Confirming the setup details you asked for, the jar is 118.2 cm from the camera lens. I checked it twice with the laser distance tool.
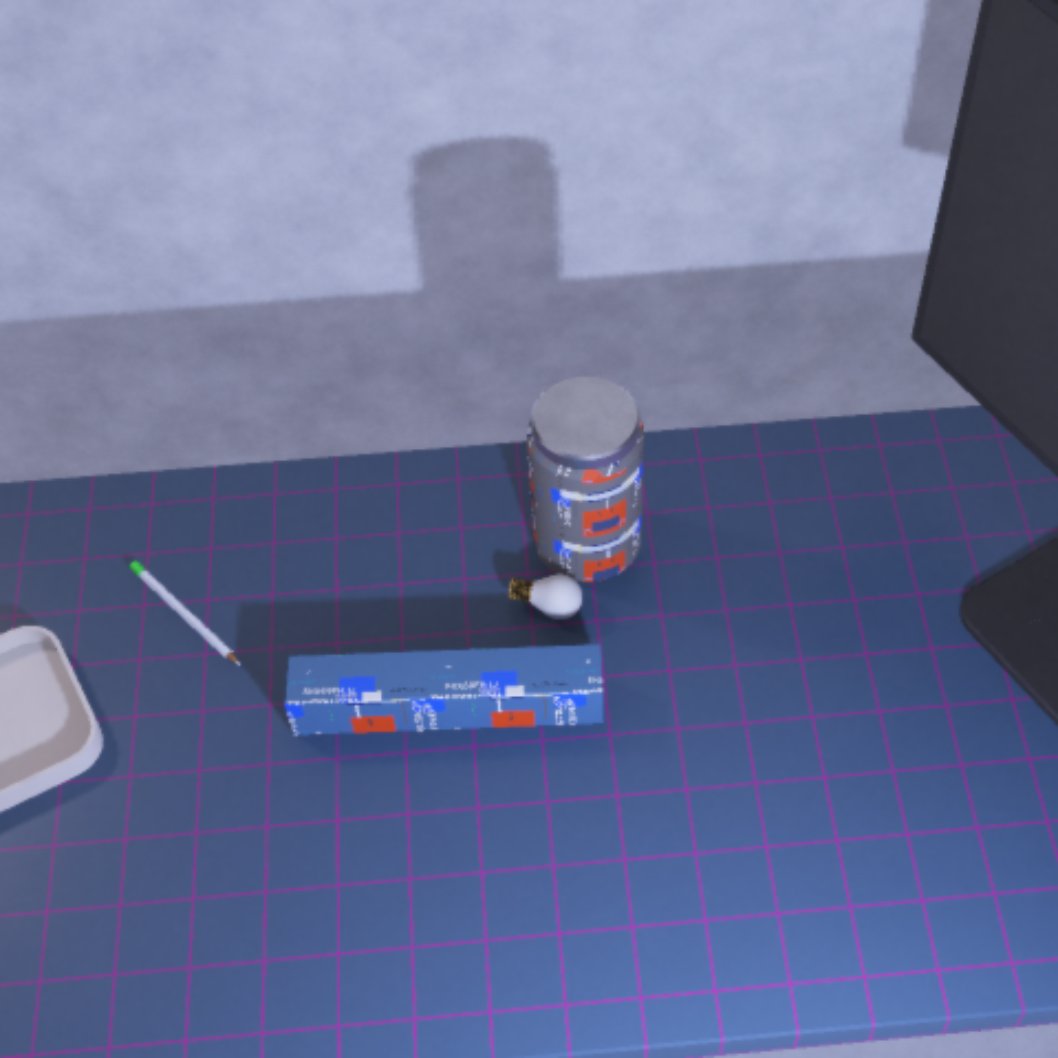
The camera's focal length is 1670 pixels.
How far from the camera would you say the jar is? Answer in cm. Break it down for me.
Depth: about 118.2 cm (your figure)
There's nothing to calculate: the depth is 118.2 cm.
